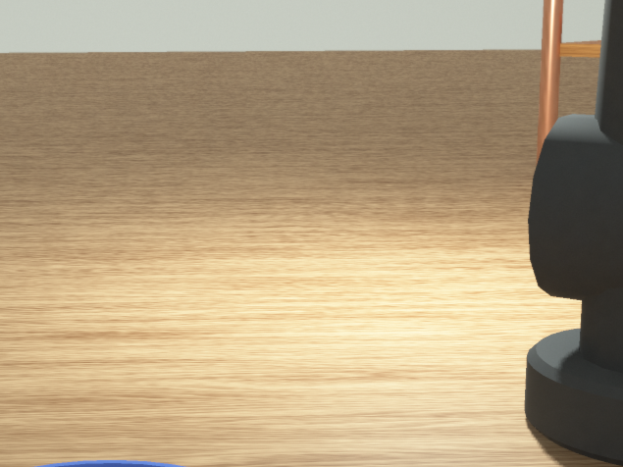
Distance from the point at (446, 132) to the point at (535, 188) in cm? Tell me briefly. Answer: About 128.4 cm apart.
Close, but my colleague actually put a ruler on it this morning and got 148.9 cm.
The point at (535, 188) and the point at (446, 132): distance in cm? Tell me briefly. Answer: Using the given value, 148.9 cm.
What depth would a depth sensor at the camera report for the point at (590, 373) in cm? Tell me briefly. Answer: 62.7 cm from the camera.
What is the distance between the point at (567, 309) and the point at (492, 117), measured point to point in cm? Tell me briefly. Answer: I get 151 cm.
